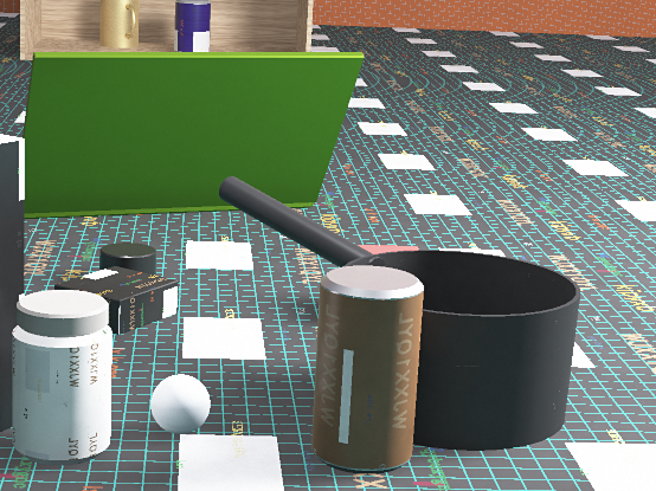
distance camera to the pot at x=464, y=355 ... 0.93 metres.
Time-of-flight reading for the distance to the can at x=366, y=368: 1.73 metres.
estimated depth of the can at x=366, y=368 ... 1.73 metres.
